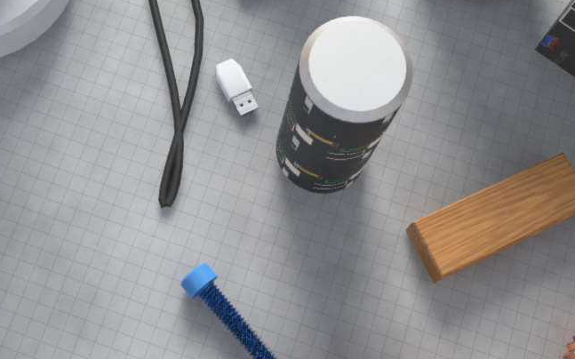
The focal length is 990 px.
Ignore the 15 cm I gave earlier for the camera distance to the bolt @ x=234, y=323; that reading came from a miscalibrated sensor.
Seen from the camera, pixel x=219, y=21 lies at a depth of 60.1 cm.
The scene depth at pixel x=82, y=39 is 58.9 cm.
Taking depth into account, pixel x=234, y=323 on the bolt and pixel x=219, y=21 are 18.5 cm apart.
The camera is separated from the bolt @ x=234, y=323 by 53.9 cm.
